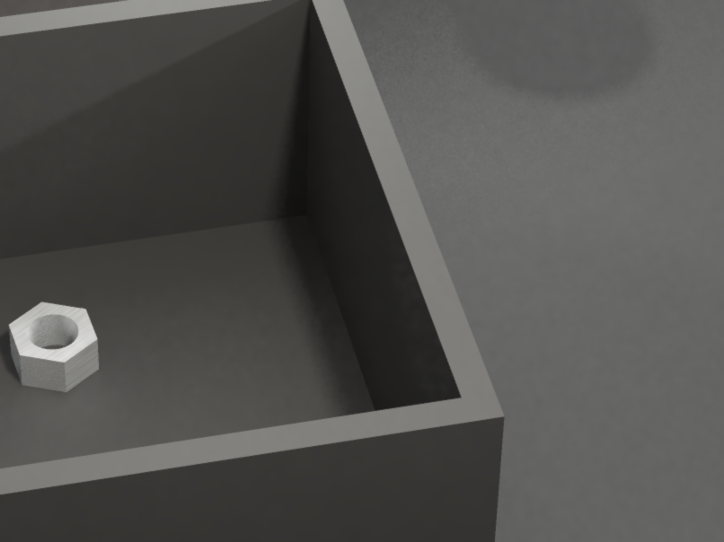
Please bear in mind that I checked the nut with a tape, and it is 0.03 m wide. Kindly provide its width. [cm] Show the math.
True size: about 3.0 cm, as given
No estimate is needed, so the answer is 3.0 cm.
